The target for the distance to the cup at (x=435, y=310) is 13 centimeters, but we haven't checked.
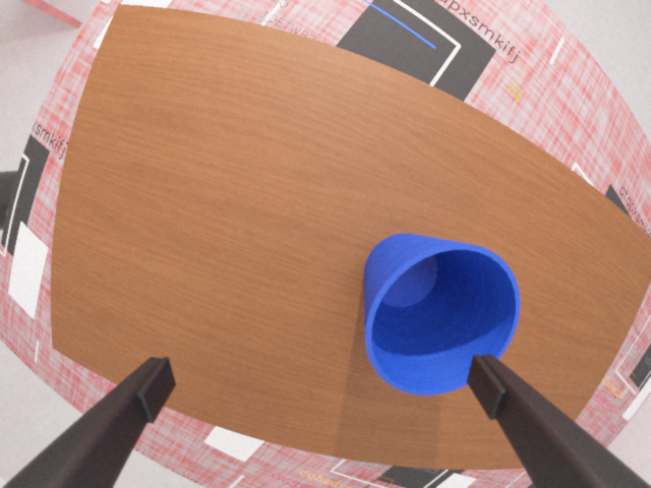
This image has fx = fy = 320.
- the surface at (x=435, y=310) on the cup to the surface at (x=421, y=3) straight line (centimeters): 24
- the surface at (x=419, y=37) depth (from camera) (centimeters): 20
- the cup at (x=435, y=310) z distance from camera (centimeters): 22
